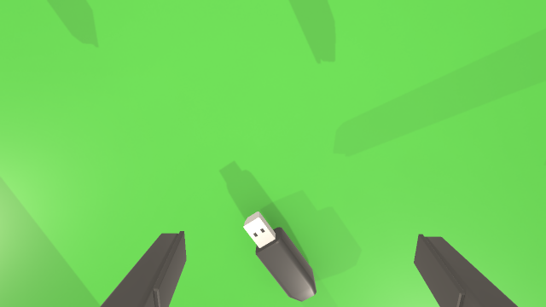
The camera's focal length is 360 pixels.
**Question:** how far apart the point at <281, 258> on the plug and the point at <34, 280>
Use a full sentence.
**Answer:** In the real scene, the point at <281, 258> on the plug and the point at <34, 280> are separated by 12 cm, point to point.

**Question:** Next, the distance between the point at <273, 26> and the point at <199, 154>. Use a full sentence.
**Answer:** The straight-line distance between the point at <273, 26> and the point at <199, 154> is 5.9 cm.

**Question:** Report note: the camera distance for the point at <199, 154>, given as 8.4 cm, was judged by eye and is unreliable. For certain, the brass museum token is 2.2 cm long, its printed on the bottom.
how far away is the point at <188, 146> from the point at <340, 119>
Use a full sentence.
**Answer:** Measured in 3D, the distance from the point at <340, 119> to the point at <188, 146> is 6.3 cm.

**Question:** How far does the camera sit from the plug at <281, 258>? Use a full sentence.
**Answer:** The distance from the camera to the plug at <281, 258> is 14.7 cm.

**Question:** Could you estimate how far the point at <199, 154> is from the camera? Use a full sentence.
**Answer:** In camera coordinates, the point at <199, 154> has a depth of 14.9 cm.

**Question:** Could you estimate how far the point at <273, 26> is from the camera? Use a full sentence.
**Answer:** The camera is separated from the point at <273, 26> by 13.4 cm.

